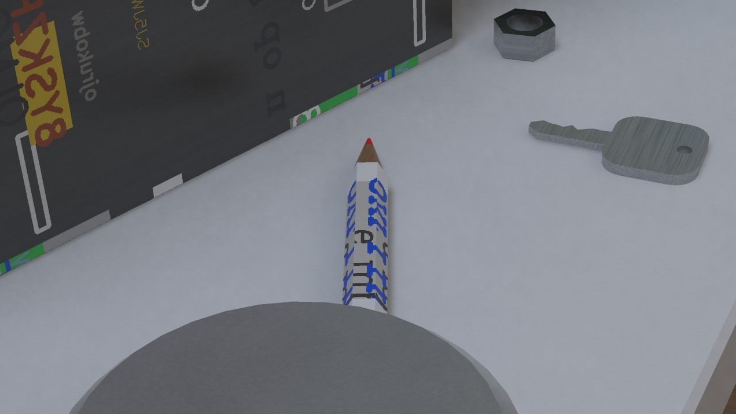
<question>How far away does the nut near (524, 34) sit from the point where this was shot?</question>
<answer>427 mm</answer>
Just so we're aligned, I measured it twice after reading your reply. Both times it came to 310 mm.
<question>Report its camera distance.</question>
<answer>310 mm</answer>
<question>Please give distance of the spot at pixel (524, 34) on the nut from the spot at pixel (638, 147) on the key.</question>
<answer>43 mm</answer>
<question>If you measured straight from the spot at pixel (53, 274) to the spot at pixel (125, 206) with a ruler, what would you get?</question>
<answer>21 mm</answer>
